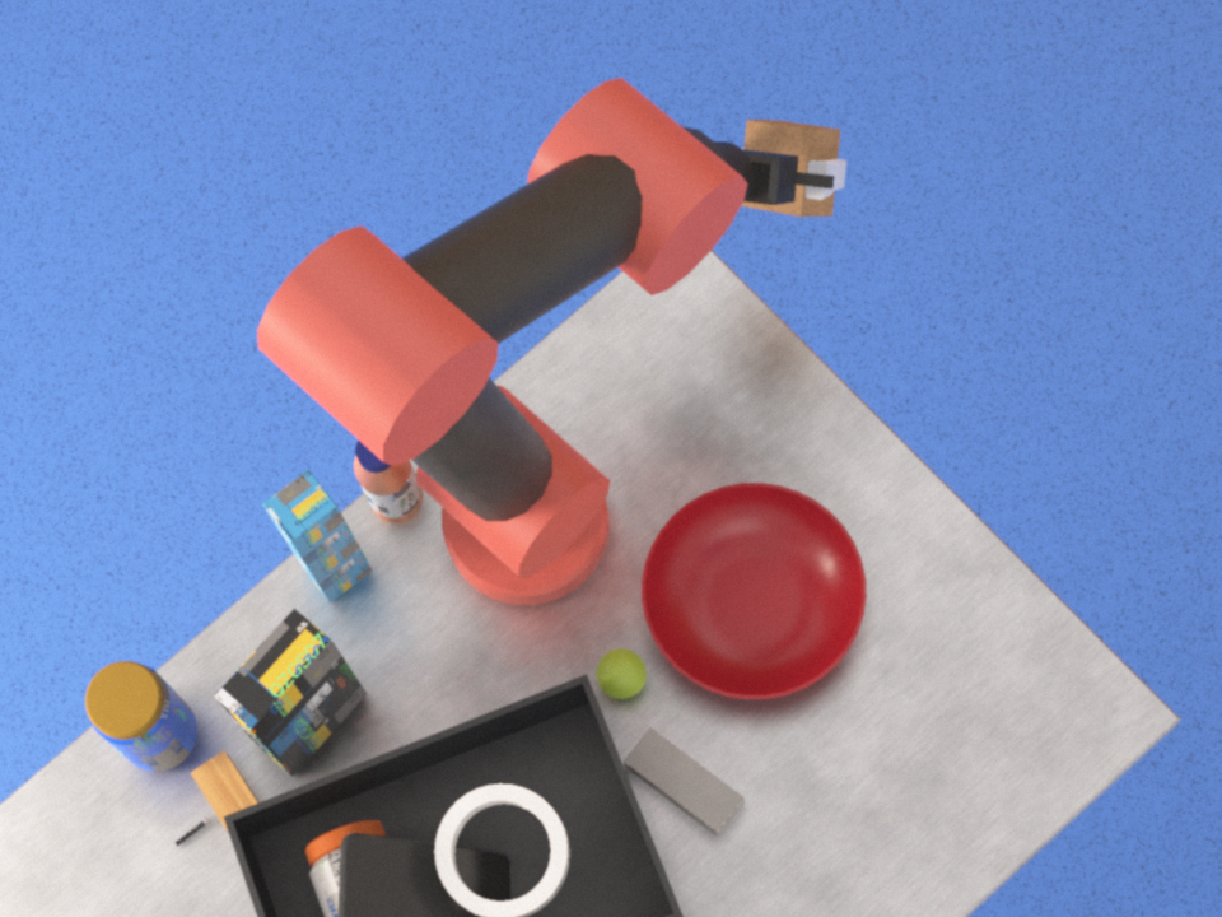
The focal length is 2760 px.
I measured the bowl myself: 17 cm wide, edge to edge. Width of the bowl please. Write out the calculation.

Real size = 17.0 cm (from the question)
No estimate is needed, so the answer is 17.0 cm.
